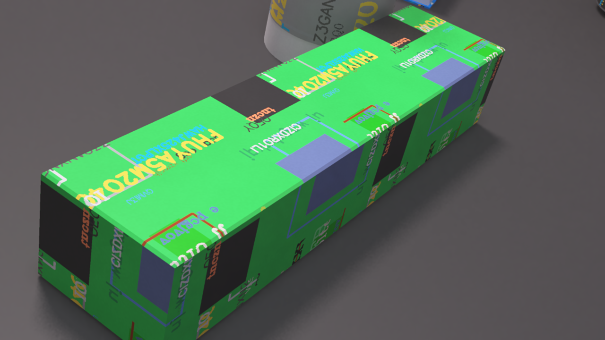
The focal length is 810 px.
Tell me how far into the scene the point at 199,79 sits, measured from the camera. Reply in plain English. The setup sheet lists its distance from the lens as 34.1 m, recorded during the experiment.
About 34.1 centimeters, going by the photo. Is 34.1 m a typo?

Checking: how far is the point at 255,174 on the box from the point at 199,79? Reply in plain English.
12.2 centimeters or so.

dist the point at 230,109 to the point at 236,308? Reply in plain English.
approx 6.2 centimeters

